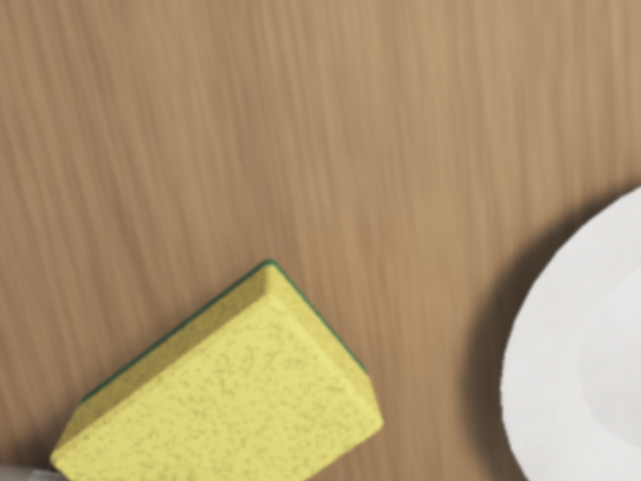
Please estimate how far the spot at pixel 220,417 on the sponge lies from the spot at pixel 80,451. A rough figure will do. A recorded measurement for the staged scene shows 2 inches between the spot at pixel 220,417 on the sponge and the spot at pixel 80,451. The straight-line distance between the spot at pixel 220,417 on the sponge and the spot at pixel 80,451 is 2 inches.
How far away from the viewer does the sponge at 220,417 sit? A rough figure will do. Relative to the camera, the sponge at 220,417 sits at a depth of 9 inches.
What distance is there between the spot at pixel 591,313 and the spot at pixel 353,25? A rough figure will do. The straight-line distance between the spot at pixel 591,313 and the spot at pixel 353,25 is 6 inches.
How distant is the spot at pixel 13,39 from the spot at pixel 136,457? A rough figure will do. The segment joining the spot at pixel 136,457 and the spot at pixel 13,39 has a length of 6 inches.
